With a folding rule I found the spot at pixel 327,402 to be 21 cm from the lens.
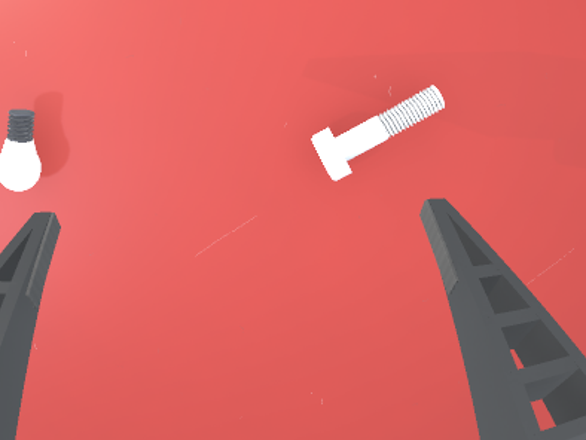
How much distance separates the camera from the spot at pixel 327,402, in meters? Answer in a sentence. It's 0.21 metres.
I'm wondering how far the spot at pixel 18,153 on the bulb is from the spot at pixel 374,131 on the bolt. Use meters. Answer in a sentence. I get 0.13 metres.
